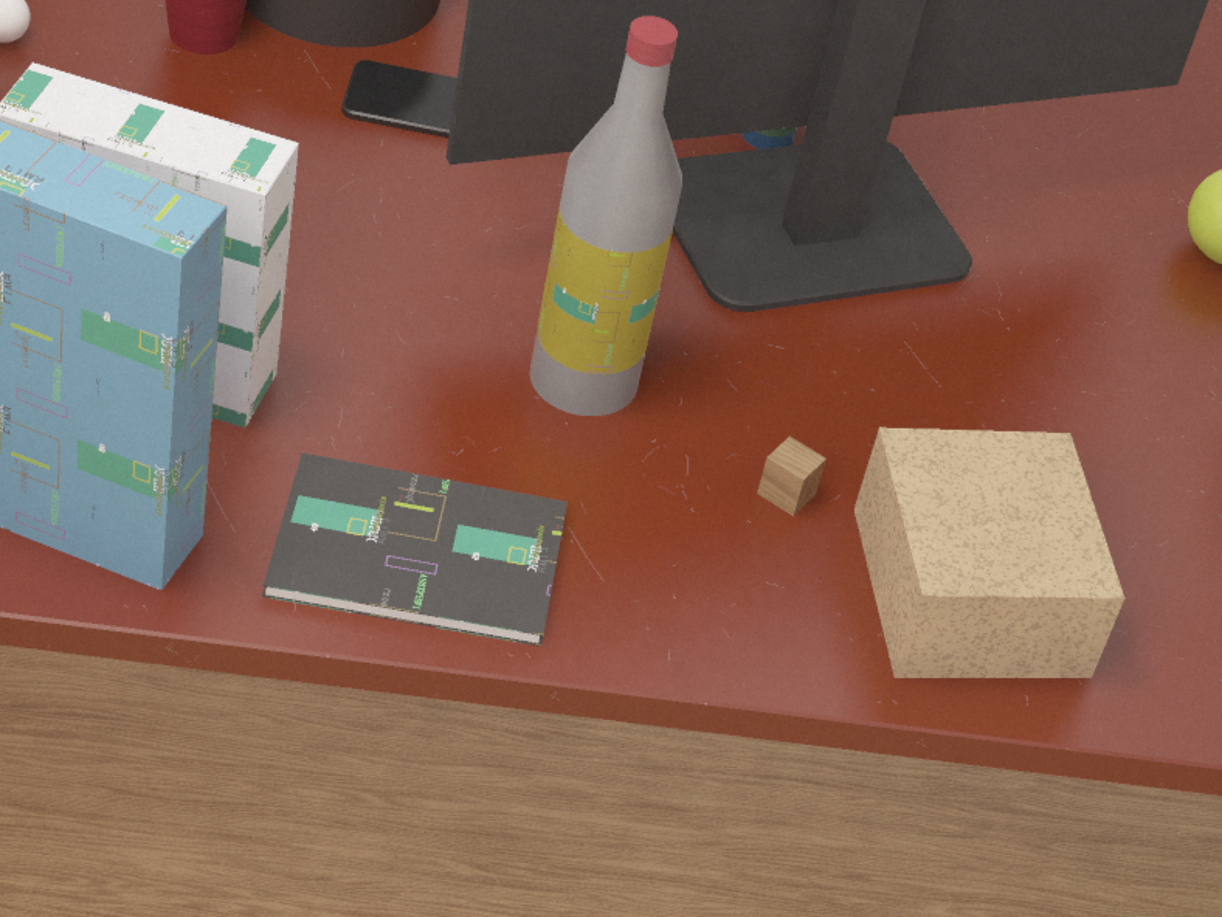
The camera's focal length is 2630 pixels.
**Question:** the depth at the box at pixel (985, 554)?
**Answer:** approximately 1.68 m

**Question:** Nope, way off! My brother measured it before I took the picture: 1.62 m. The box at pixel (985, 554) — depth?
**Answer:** 1.62 m

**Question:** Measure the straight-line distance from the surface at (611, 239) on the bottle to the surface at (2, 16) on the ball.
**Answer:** approximately 0.53 m

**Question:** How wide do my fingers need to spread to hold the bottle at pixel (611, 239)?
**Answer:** approximately 0.07 m

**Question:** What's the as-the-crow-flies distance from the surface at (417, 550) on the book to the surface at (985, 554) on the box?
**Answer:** approximately 0.35 m

